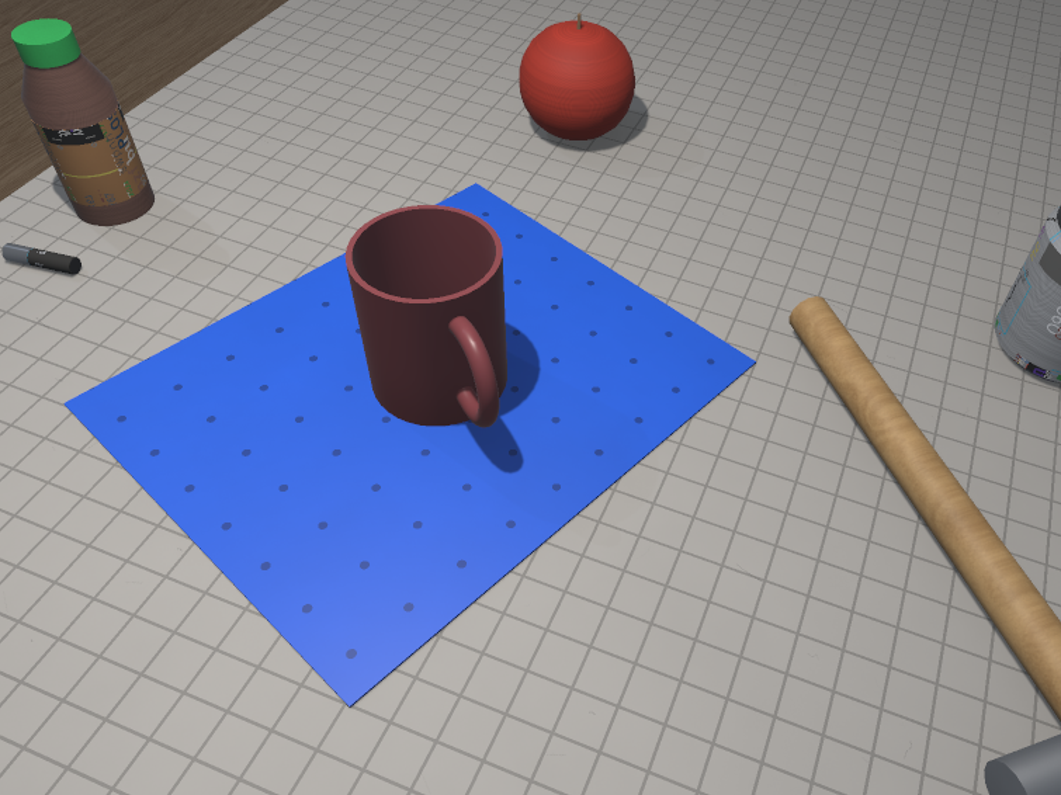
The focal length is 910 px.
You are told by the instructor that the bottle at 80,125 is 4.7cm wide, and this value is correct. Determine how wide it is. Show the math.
Real size ≈ 4.7 cm (as stated)
There's nothing to calculate: the width is 4.7 cm.
